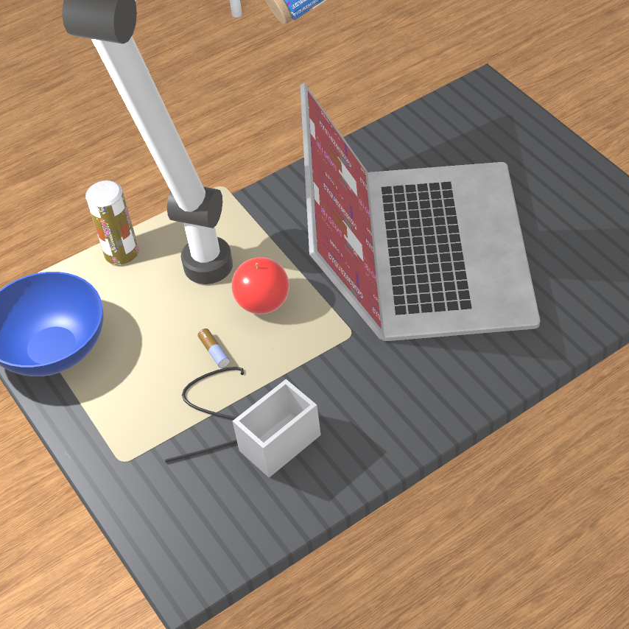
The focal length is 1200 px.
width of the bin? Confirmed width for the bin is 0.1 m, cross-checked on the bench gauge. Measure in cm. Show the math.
True size = 10.0 cm (from the question)
No estimate is needed, so the answer is 10.0 cm.
